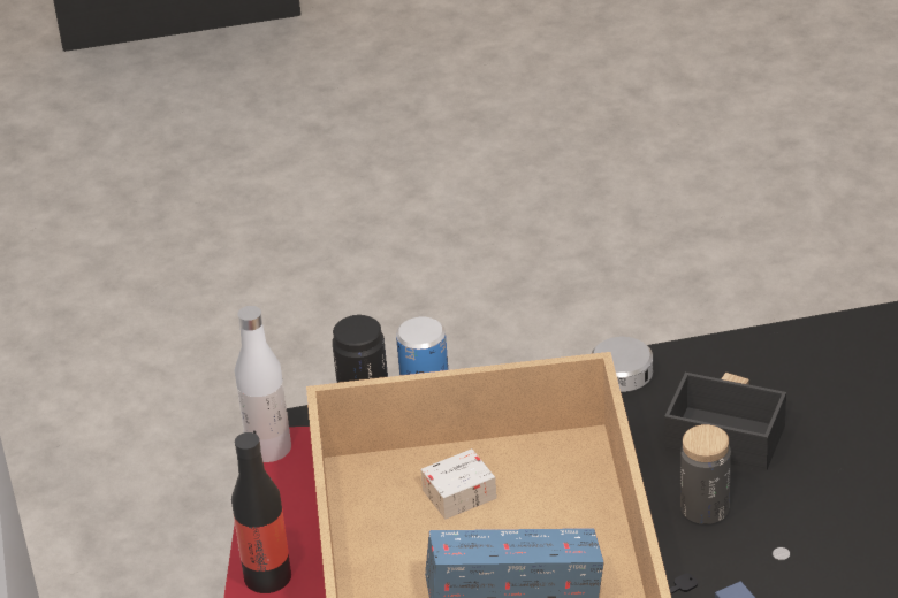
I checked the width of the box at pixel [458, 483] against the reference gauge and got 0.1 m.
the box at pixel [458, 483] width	0.1 m
